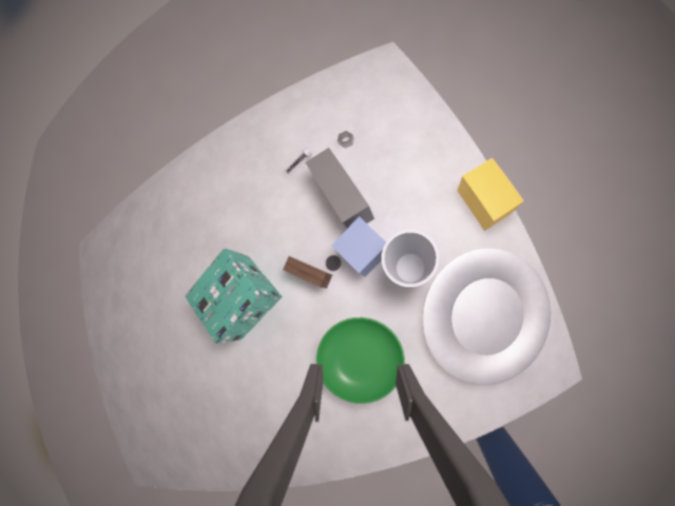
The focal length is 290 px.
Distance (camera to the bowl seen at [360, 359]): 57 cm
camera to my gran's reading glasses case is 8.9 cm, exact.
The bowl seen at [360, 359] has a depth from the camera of 57 cm.
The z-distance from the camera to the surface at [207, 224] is 73.3 cm.
